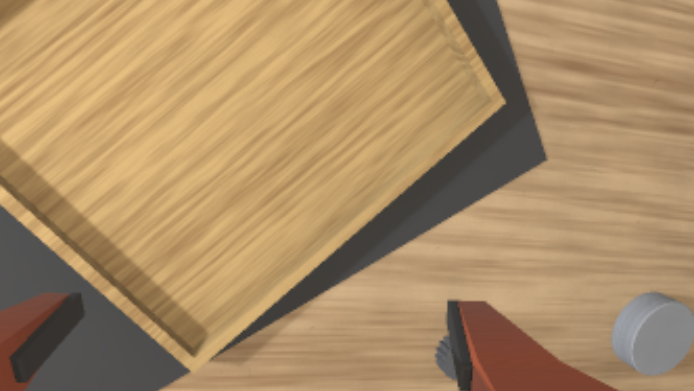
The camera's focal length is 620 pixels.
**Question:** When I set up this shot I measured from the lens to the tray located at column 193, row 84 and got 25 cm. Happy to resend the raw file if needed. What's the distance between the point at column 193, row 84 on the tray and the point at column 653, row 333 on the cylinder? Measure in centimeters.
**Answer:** about 28.1 cm

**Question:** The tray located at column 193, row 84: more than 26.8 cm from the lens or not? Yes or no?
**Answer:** no

